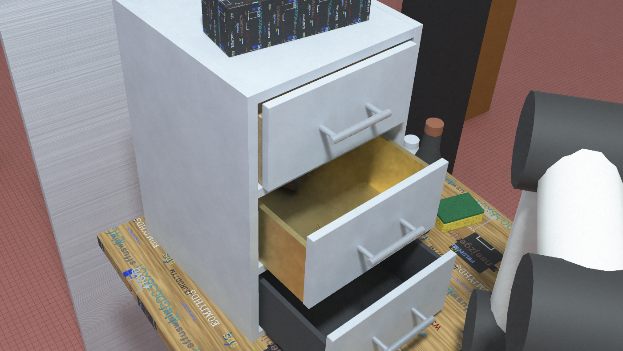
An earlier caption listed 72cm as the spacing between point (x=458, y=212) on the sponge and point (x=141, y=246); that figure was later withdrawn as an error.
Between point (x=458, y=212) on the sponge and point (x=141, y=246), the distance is 57cm.
